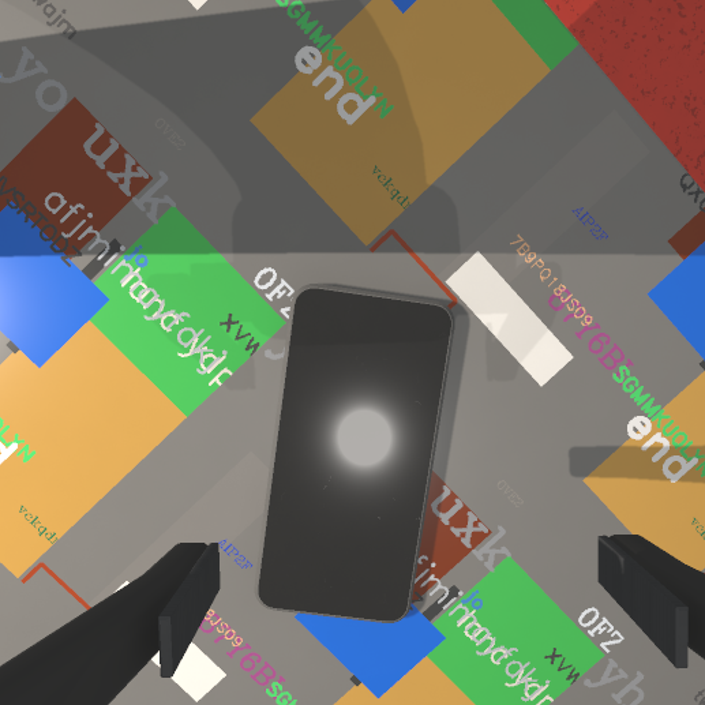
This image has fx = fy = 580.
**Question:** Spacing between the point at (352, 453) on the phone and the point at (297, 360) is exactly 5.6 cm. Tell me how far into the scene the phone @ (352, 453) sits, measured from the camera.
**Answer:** 30 cm

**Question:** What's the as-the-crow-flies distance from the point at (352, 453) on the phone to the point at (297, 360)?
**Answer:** 5.6 cm

